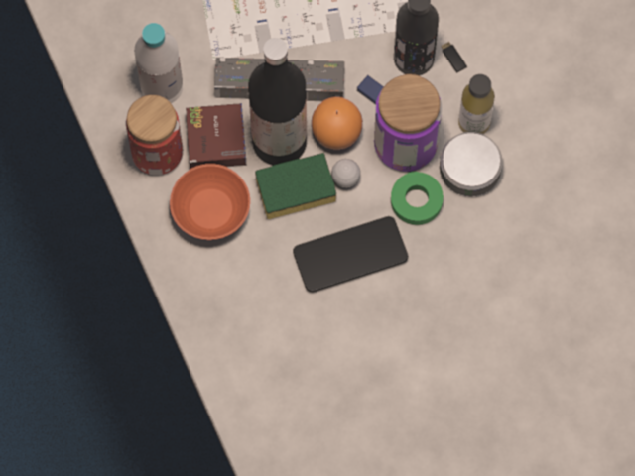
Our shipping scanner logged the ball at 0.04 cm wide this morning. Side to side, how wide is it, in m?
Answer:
About 0.04 m, going by the photo. Is 0.04 cm a typo?
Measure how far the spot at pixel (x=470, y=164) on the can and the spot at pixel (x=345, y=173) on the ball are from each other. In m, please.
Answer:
0.17 m.
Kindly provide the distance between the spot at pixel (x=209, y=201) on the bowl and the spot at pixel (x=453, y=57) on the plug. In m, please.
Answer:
0.4 m.
